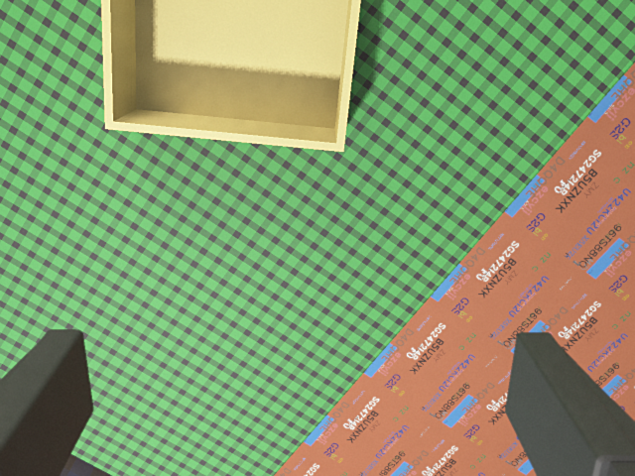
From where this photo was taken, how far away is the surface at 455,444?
63.6 inches
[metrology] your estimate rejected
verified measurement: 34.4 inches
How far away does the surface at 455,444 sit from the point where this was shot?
34.4 inches
